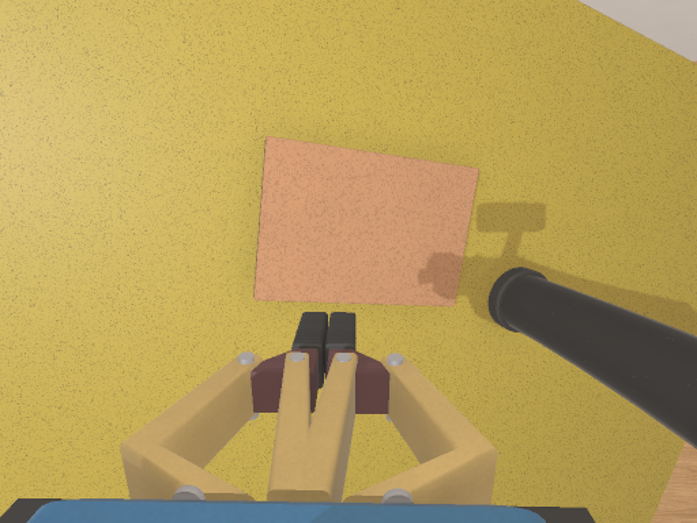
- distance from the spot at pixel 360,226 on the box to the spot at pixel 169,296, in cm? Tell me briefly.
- Around 22.3 cm.
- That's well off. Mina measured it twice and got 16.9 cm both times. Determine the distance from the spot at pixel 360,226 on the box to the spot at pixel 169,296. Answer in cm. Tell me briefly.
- The answer is 16.9 cm.
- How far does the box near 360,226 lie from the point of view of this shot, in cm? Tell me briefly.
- 33 cm.
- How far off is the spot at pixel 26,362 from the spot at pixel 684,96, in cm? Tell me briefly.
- 67.5 cm
